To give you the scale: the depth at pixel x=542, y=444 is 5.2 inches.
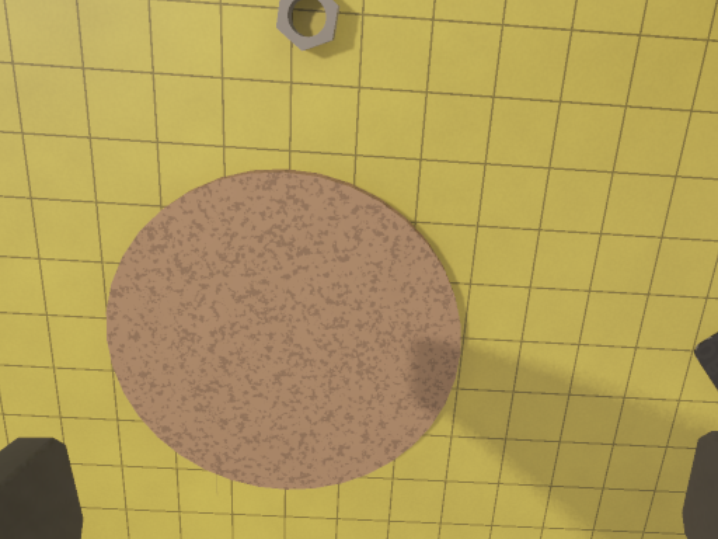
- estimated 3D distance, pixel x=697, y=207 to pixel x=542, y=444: 2.3 inches
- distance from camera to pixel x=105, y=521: 5.6 inches
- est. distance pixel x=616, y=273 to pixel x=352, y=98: 2.4 inches
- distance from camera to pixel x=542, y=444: 5.2 inches
